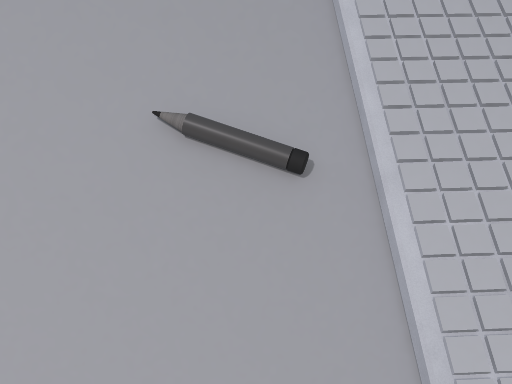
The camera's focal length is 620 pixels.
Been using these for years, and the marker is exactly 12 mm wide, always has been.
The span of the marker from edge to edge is 12 mm.
